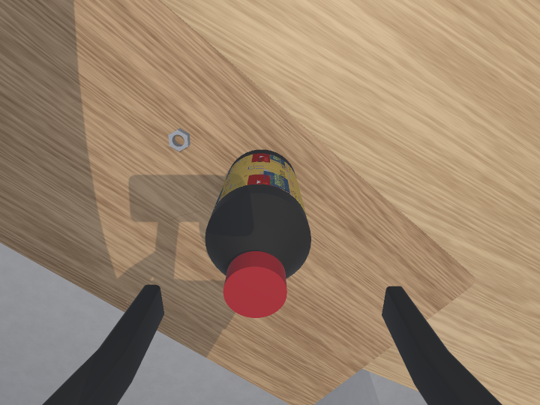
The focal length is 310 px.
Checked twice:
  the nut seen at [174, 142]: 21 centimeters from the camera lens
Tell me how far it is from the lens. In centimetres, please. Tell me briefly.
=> 21 centimeters.
